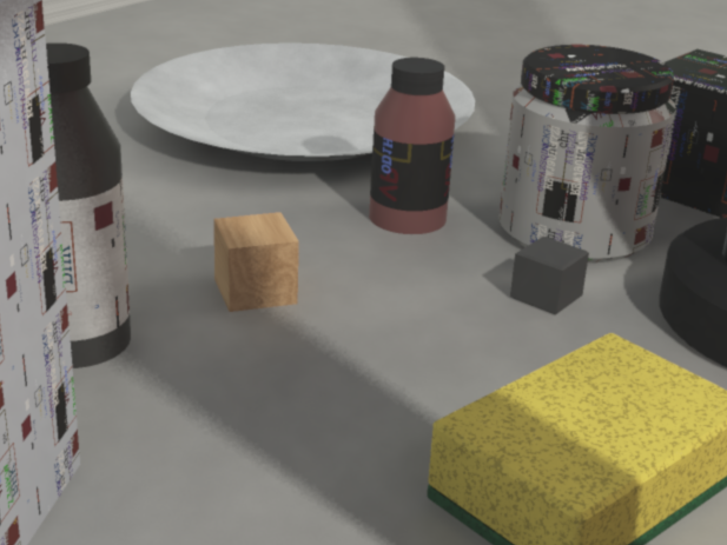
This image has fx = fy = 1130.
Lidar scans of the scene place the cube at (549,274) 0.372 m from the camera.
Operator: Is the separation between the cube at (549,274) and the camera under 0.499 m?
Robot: yes
